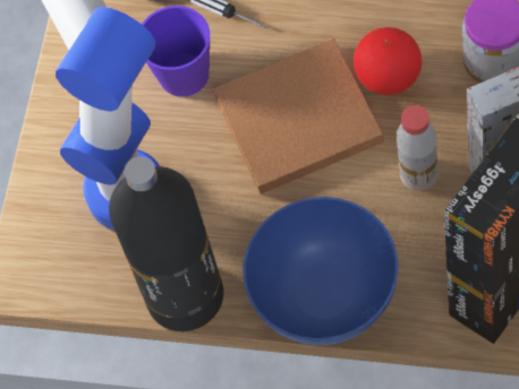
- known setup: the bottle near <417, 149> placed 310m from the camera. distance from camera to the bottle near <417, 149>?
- About 2.02m, going by the photo. Is 310m a typo?
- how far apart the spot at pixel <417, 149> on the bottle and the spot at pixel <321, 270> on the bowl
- 0.18m
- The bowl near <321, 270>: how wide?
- 0.17m
